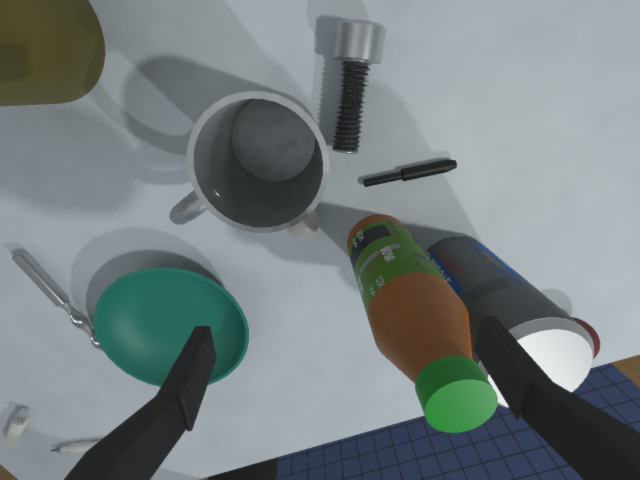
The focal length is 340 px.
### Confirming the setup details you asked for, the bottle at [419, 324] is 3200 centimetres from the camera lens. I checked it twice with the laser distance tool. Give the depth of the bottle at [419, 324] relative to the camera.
3200 centimetres can't be right. It looks like about 16 centimetres.

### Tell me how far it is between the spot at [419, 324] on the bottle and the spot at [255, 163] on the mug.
Approximately 16.3 centimetres.

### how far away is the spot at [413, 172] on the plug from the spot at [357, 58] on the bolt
Just about 9 centimetres.

